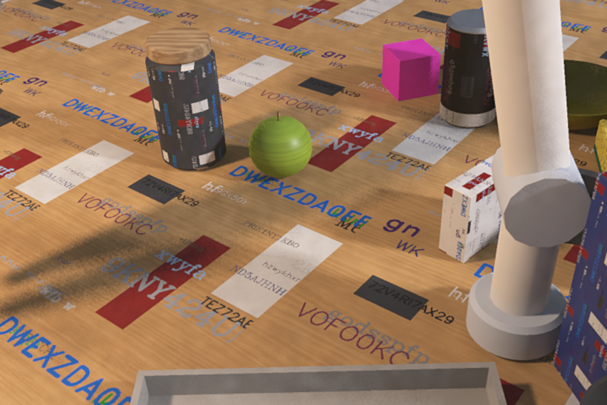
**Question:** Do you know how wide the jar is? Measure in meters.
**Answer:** Looks like 0.07 m.

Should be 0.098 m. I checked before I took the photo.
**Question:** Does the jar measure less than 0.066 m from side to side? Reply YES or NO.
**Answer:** NO

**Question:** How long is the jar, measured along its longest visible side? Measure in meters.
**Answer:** It's 0.208 m long.

